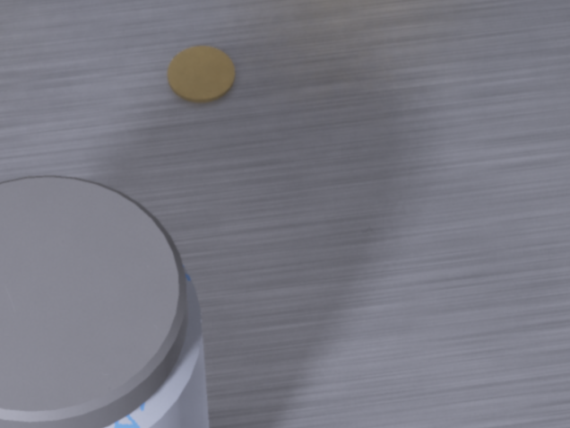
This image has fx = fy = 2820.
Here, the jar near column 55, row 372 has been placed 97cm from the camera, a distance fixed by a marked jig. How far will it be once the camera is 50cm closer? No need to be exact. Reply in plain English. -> That would be 47cm.
